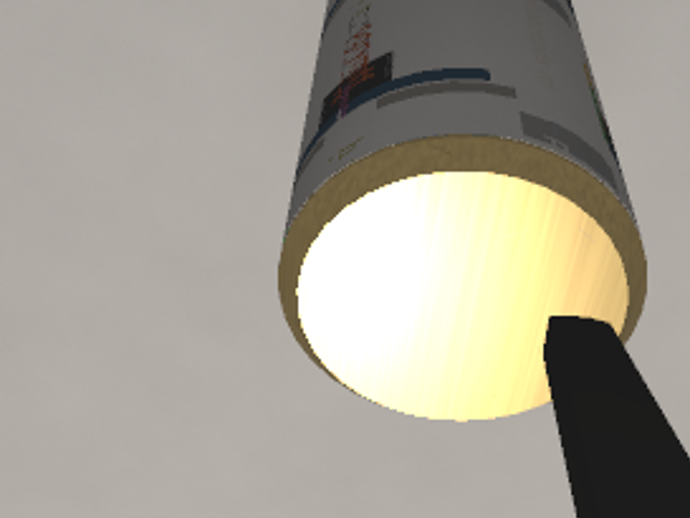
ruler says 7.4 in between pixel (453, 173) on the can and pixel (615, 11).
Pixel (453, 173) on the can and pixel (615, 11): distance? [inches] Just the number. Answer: 7.4
